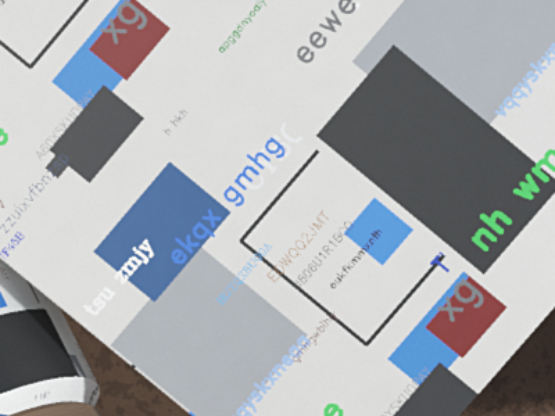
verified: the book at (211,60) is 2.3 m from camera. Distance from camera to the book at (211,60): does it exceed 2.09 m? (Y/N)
Y
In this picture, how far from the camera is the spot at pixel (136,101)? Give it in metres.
2.31 m
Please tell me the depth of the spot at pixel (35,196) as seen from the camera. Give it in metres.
2.32 m
